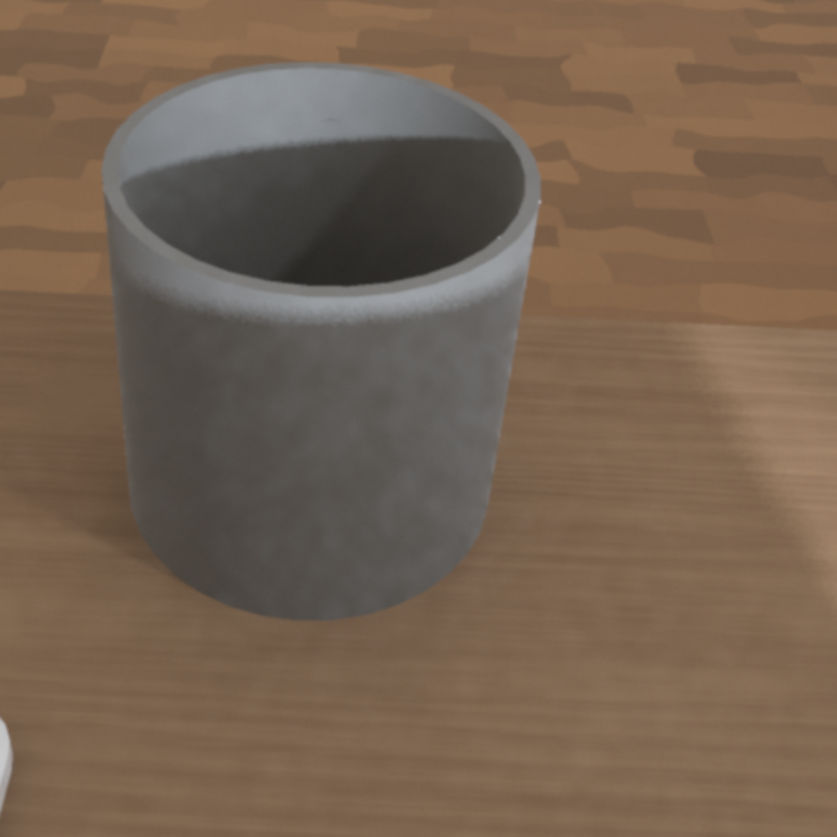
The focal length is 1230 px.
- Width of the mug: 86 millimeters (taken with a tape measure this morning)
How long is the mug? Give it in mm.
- It's 132 millimeters long.
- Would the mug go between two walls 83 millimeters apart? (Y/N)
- N.
